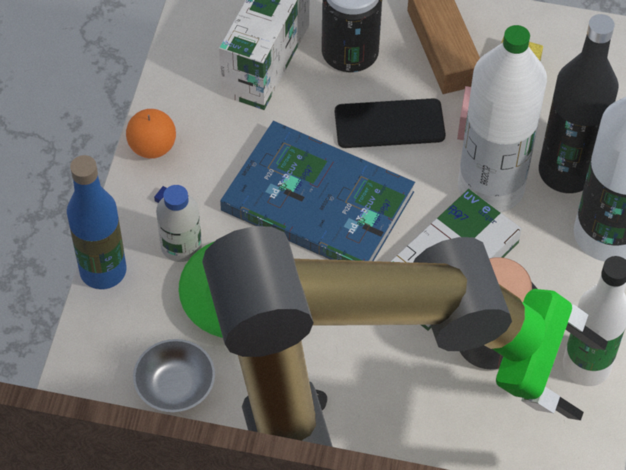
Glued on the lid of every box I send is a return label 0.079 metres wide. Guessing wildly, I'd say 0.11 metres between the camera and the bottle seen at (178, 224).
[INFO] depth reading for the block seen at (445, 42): 2.29 metres
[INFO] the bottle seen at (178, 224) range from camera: 2.09 metres
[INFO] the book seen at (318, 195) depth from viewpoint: 2.19 metres
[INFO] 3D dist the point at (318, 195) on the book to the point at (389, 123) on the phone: 0.16 metres
